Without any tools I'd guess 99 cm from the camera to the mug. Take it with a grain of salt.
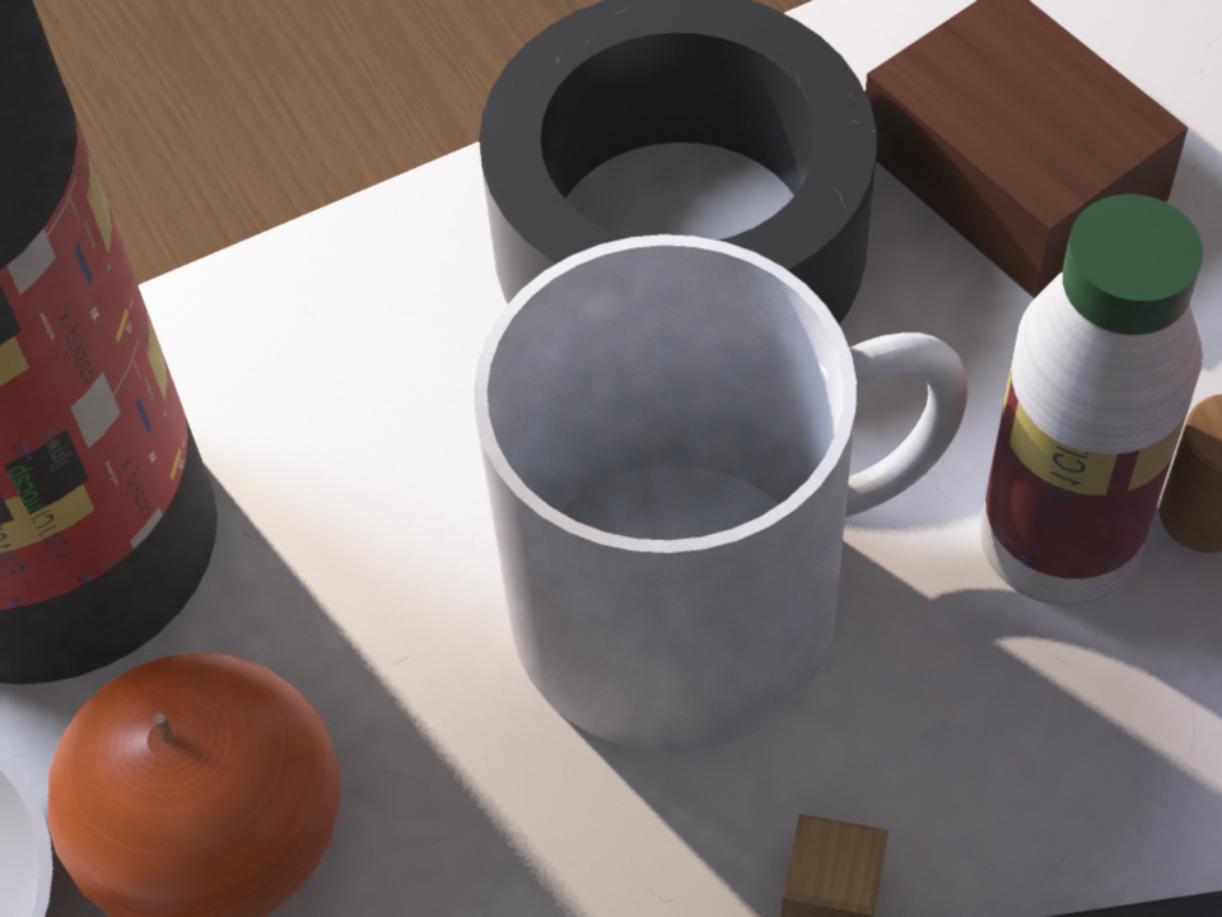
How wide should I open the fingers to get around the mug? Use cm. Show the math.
Distance: about 51.9 cm
Opposite edges: (477, 368), (837, 579)
Apparent size = sqrt((837 - 477)^2 + (579 - 368)^2) = 417 px
Focal length: about 2220 px
Physical size = distance * apparent size / focal length = 51.9 * 417 / 2220 = 9.7 cm
